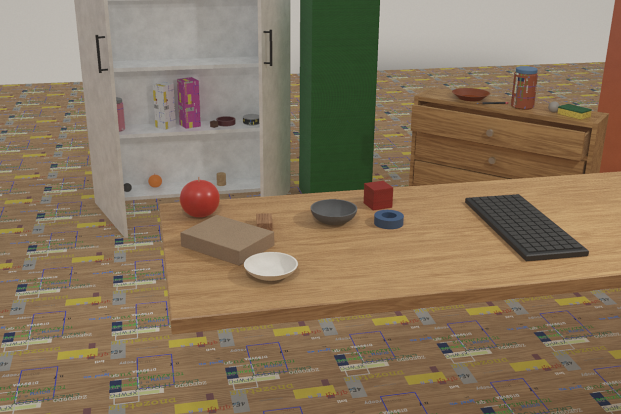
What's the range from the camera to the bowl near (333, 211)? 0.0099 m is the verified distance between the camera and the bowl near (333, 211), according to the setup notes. About 1.65 m, going by the photo. Is 0.0099 m a typo?
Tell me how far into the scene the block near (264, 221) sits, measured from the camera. 1.57 m
